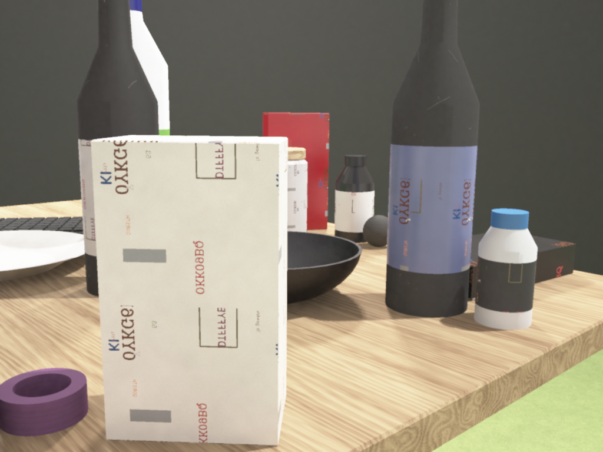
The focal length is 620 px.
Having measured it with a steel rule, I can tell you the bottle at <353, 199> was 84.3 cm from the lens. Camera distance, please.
84.3 cm.
